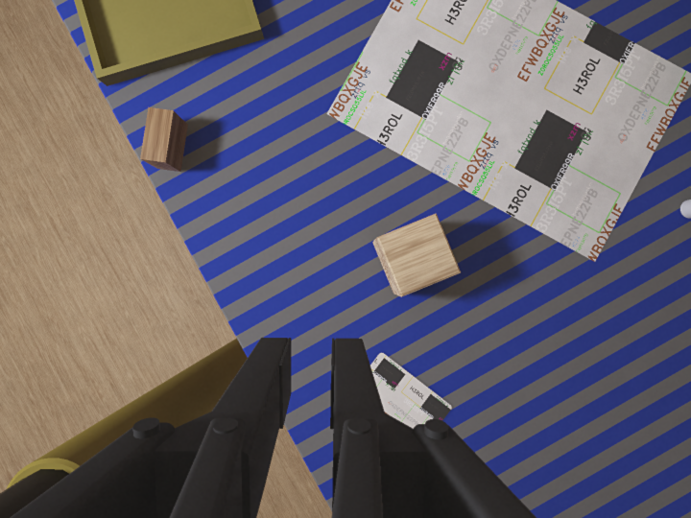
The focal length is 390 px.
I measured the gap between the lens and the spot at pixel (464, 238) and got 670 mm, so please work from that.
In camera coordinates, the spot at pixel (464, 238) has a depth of 670 mm.
